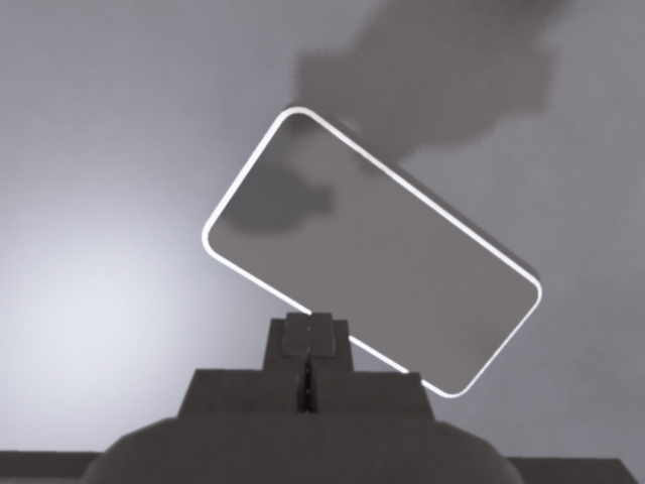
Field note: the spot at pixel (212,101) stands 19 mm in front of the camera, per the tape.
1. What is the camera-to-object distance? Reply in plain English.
Roughly 19.2 cm. The 19 mm figure must have the wrong number or unit.
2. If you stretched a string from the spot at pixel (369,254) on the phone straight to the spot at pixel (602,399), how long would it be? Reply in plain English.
Around 16.7 cm, point to point.
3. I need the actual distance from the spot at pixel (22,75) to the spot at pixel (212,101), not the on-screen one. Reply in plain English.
Just about 7.2 cm.
